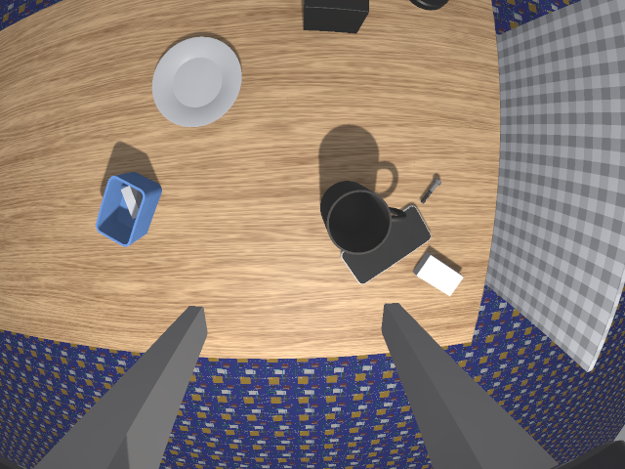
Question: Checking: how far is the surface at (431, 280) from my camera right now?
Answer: The camera is separated from the surface at (431, 280) by 561 millimeters.

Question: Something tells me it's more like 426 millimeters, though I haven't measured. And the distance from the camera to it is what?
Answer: The surface at (431, 280) has a depth from the camera of 561 millimeters.

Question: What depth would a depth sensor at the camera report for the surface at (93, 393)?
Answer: Measured from the camera, the surface at (93, 393) is 1634 millimeters away.

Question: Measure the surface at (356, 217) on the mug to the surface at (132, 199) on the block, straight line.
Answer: Going straight from the surface at (356, 217) on the mug to the surface at (132, 199) on the block covers 384 millimeters.

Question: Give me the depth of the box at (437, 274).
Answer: The distance between the lens and the box at (437, 274) is 558 millimeters.

